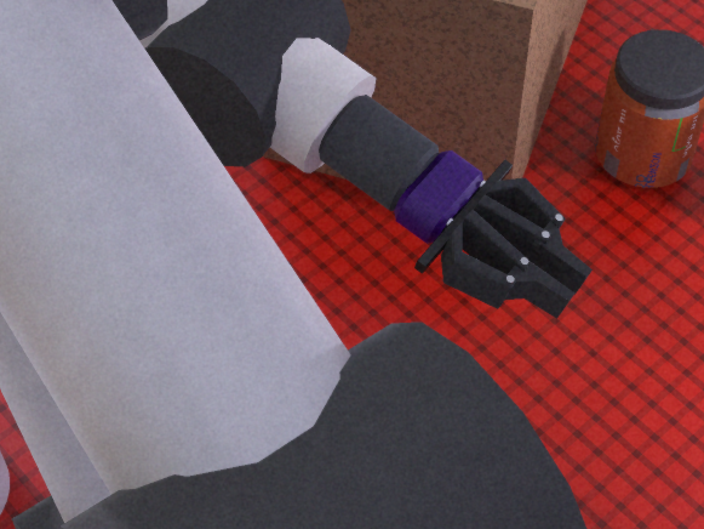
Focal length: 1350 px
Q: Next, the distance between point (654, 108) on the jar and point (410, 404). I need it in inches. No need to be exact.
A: 26
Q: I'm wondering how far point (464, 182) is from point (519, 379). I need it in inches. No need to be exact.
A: 10
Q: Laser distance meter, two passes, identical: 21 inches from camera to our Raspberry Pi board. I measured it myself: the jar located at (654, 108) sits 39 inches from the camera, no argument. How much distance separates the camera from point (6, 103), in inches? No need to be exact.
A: 16
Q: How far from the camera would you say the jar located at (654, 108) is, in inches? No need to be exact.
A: 39
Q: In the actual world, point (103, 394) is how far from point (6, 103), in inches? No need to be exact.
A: 4
